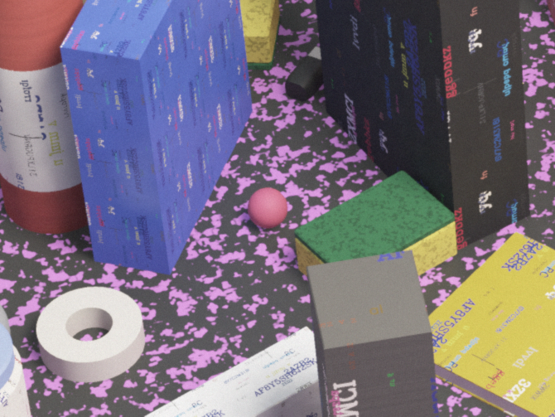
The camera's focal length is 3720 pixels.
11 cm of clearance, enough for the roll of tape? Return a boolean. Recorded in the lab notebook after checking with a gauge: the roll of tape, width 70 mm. True.
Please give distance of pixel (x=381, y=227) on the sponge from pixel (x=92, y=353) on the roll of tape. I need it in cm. About 21 cm.
